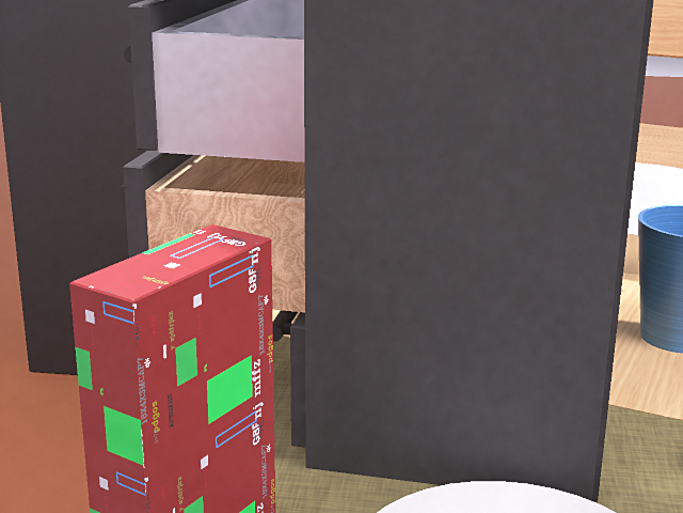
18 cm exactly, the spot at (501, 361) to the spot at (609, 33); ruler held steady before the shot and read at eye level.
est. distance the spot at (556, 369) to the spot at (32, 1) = 147.4 cm
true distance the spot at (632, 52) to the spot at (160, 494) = 29.6 cm
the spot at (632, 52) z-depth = 49.1 cm
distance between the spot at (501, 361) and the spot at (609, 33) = 18 cm
